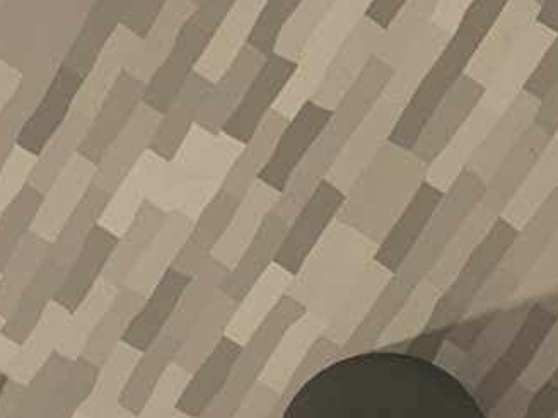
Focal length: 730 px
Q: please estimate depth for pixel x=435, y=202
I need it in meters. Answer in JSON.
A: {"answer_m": 0.279}
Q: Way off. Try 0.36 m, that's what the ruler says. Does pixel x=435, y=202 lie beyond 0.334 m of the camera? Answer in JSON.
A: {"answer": true}
